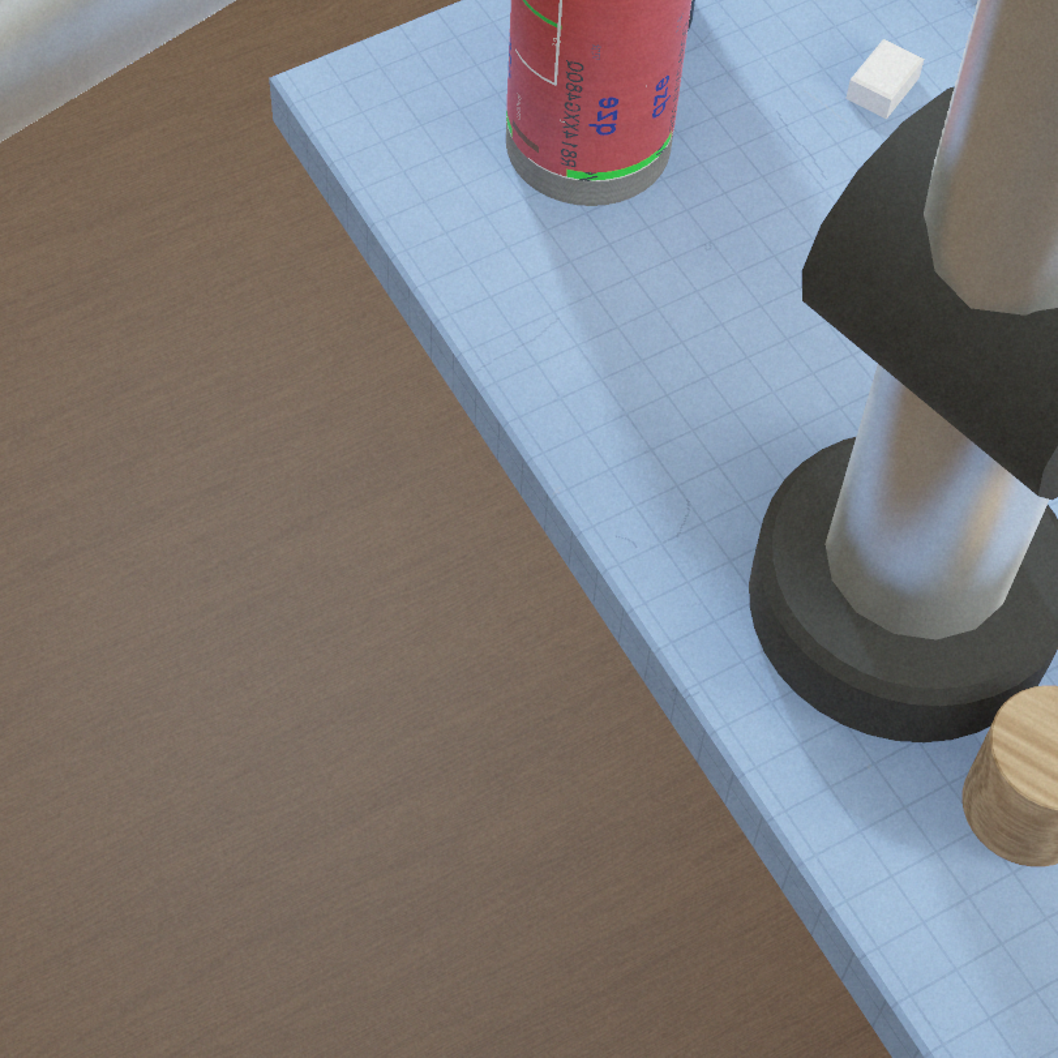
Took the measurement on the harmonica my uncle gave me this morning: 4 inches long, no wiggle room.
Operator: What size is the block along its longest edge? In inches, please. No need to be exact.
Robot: 1 inch
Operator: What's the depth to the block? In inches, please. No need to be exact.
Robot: 34 inches
